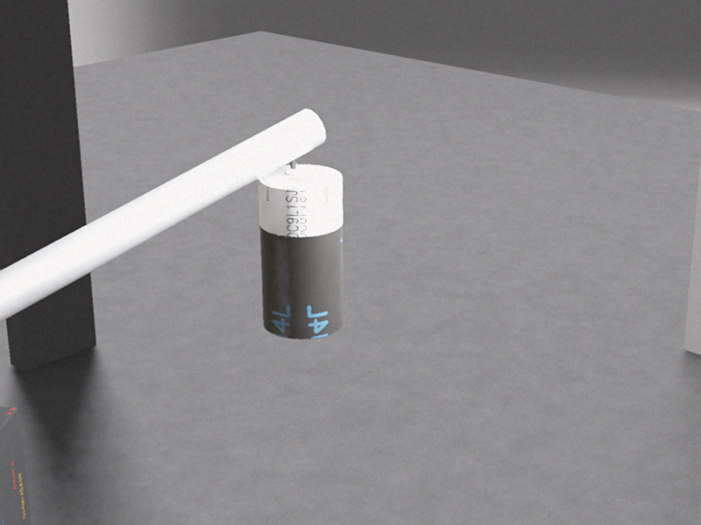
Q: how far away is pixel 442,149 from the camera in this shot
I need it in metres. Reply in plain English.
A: That's 4.632 m.
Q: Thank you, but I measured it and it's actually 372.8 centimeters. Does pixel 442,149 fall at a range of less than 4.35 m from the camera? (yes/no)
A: Yes
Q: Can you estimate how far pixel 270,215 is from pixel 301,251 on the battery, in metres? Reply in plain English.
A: It comes to 0.012 m.
